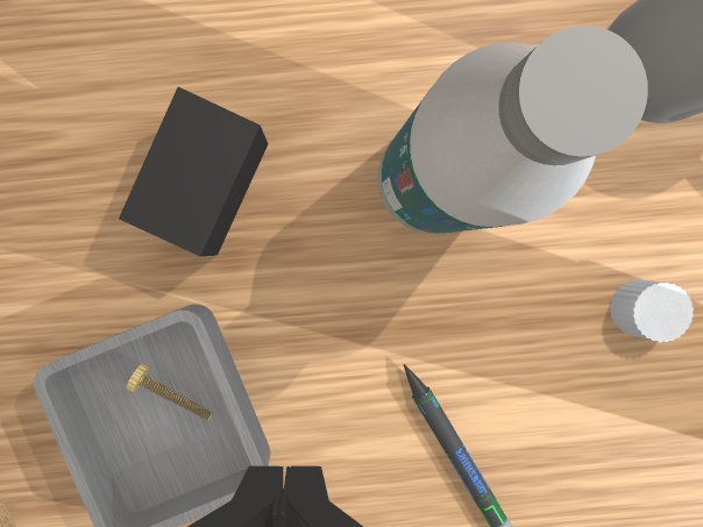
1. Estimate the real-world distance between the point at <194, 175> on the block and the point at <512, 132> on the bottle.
141 mm
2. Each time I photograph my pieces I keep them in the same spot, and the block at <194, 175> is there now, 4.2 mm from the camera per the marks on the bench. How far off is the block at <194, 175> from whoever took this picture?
About 219 mm, going by the photo. Is 4.2 mm a typo?
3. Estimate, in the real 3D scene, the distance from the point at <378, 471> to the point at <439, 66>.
215 mm
